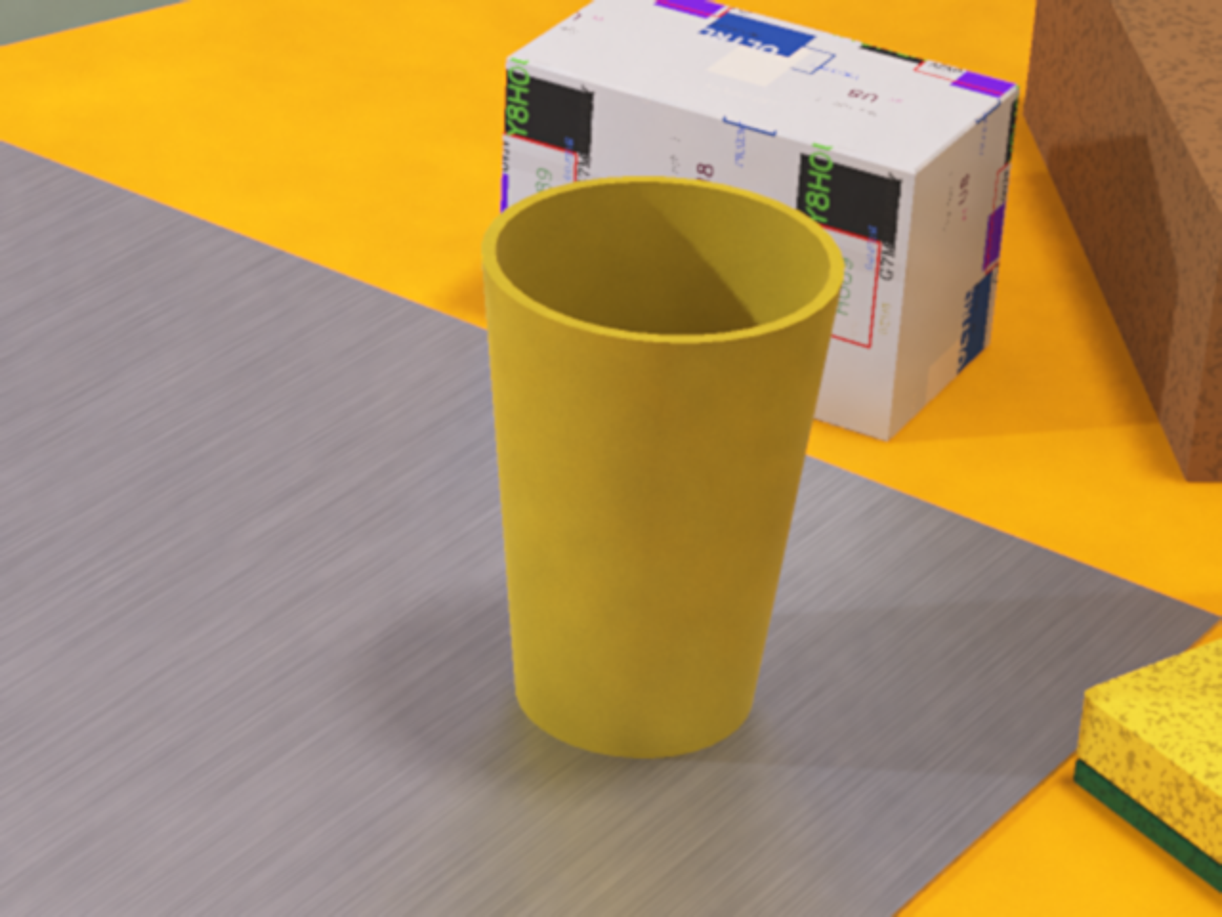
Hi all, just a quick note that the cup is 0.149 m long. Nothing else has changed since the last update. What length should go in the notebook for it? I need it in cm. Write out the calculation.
Real size = 14.9 cm (given)
Answer: 14.9 cm
